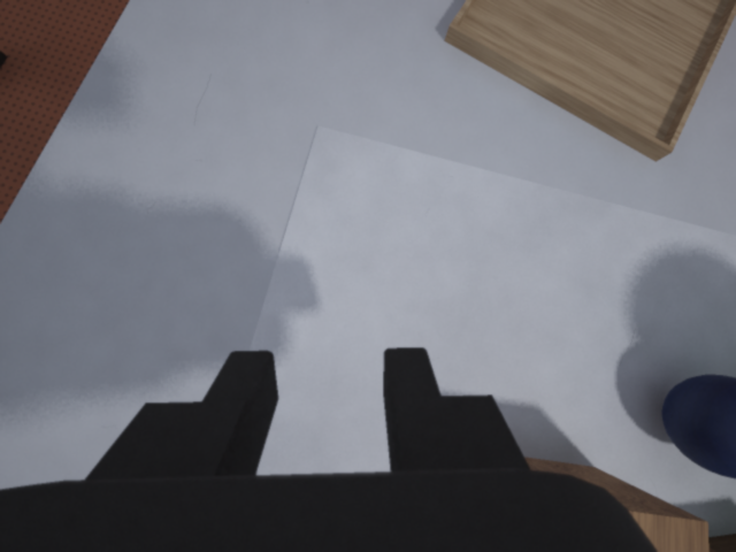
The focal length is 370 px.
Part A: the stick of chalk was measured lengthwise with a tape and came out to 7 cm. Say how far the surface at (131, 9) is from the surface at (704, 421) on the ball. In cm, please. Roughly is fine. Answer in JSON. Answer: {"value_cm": 35}
